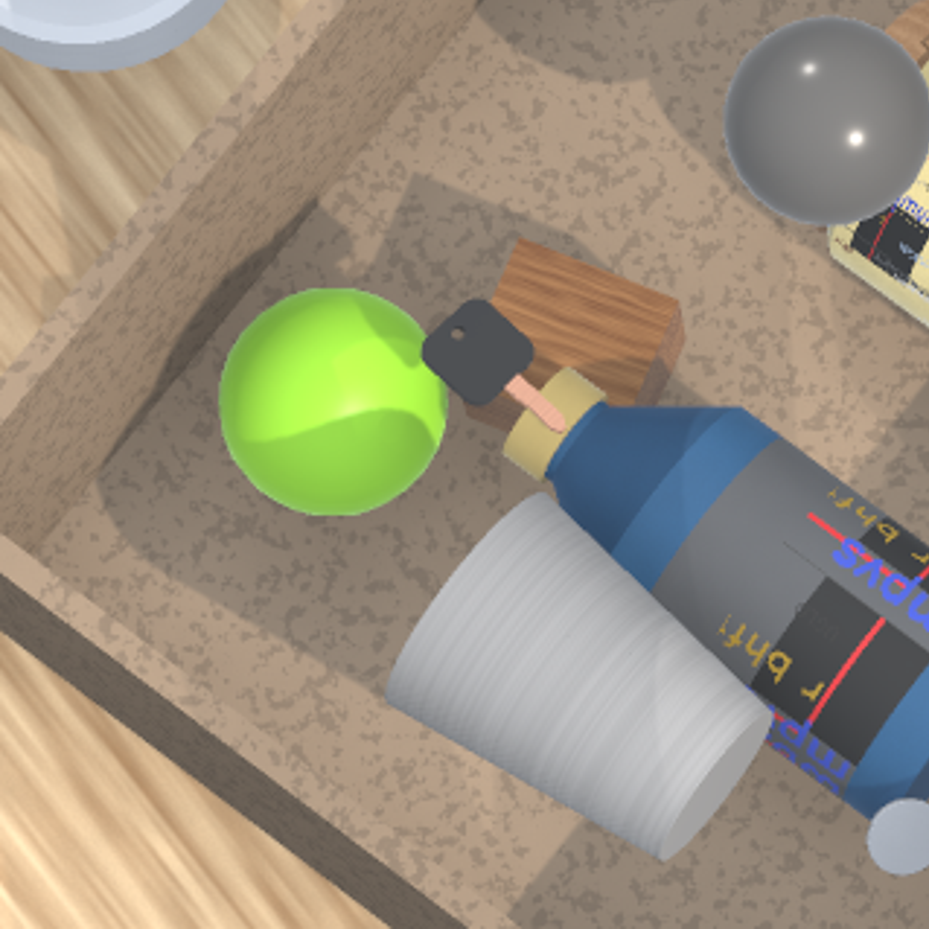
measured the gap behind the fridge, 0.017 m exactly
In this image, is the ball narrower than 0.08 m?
Yes.
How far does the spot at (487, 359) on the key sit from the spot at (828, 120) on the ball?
0.12 m.
